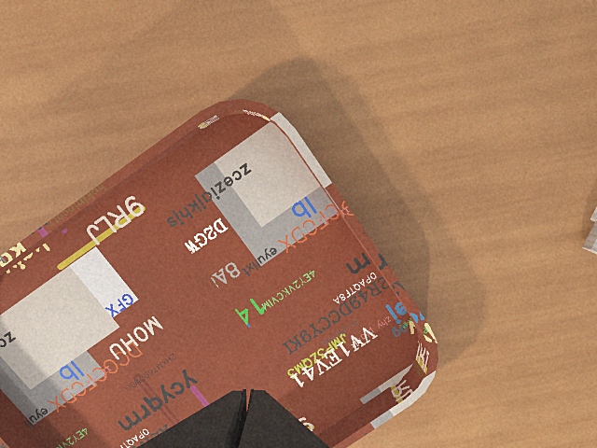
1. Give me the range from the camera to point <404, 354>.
around 23.3 centimeters
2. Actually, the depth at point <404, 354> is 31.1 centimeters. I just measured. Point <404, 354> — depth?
31.1 centimeters
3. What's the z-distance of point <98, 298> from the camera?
around 29.3 centimeters
